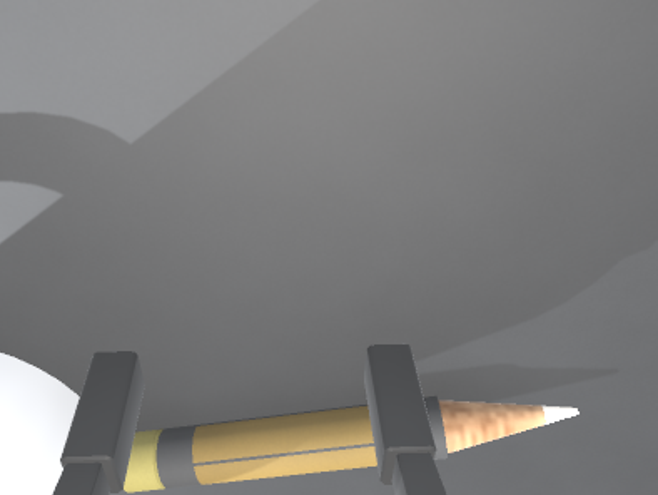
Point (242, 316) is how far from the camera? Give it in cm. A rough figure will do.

14

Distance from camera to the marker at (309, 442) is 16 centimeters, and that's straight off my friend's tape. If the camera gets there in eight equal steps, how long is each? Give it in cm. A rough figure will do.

2

